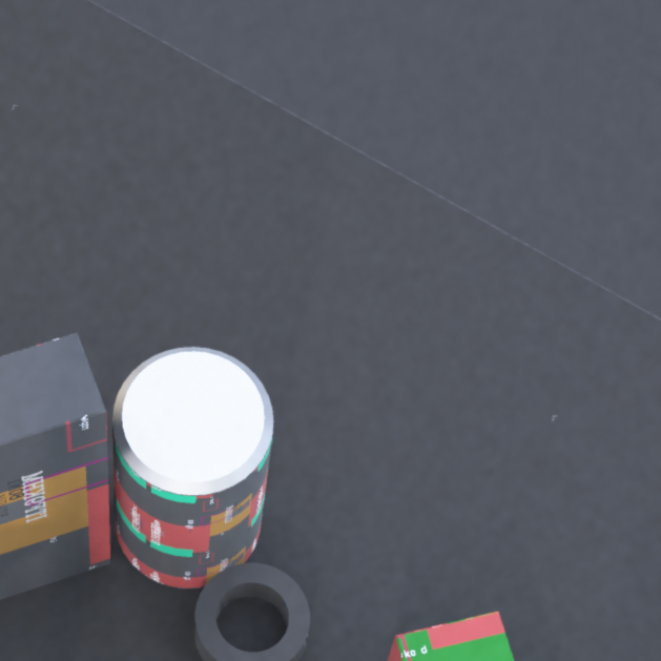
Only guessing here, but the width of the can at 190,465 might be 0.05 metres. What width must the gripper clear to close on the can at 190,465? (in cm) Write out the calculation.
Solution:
Distance ≈ 100.7 cm
Endpoints: (114, 467), (267, 467)
Size in pixels = 267 − 114 = 153 px
Focal length ≈ 2450 px
Actual size = distance × size in pixels / focal length = 100.7 × 153 / 2450 = 6.3 cm
